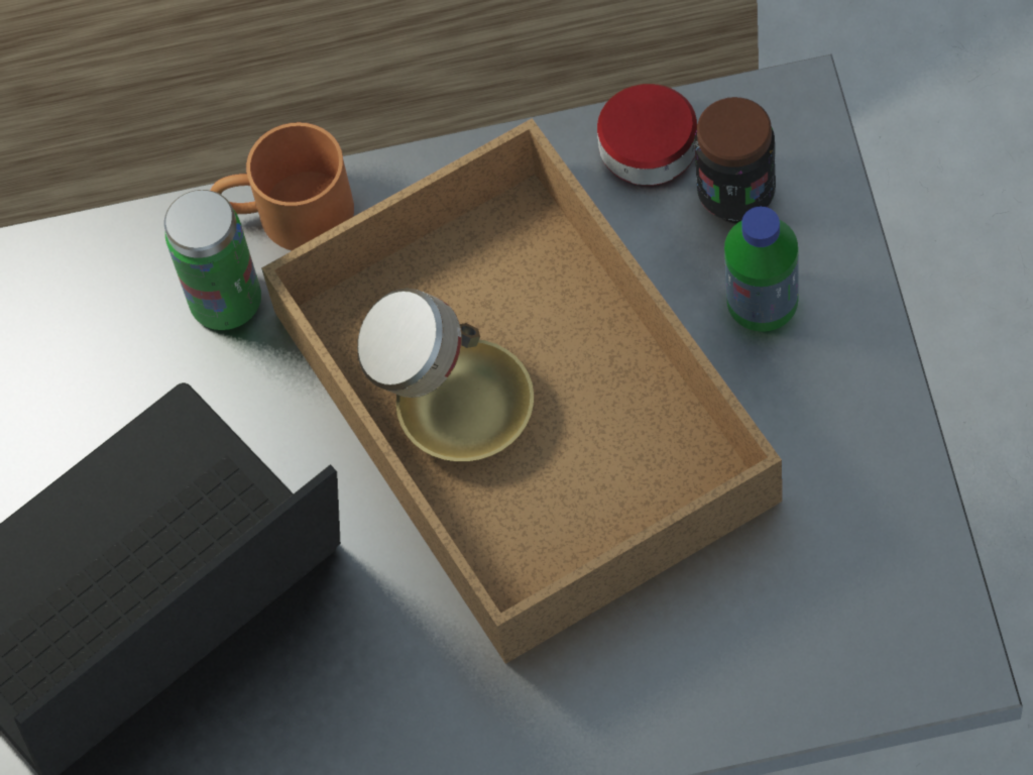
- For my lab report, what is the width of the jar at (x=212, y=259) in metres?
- The physical width of the jar at (x=212, y=259) comes out to 0.06 meters.
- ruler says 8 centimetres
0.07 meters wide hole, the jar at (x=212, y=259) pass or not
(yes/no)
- No.
